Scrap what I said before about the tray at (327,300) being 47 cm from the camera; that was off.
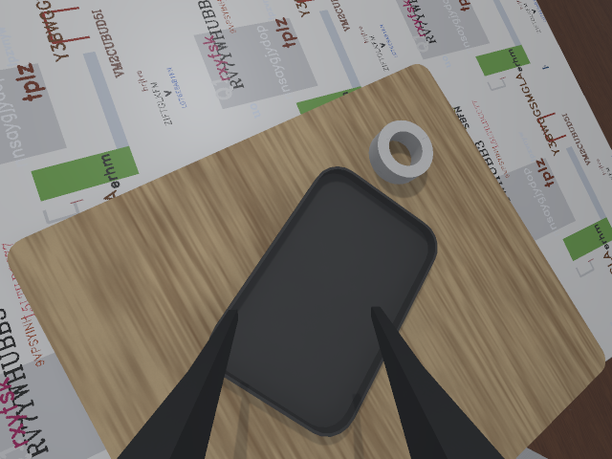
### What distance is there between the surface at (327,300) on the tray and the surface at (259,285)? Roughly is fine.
About 6 cm

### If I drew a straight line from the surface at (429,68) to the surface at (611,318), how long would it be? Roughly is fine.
About 31 cm

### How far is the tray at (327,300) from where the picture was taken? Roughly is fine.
About 26 cm

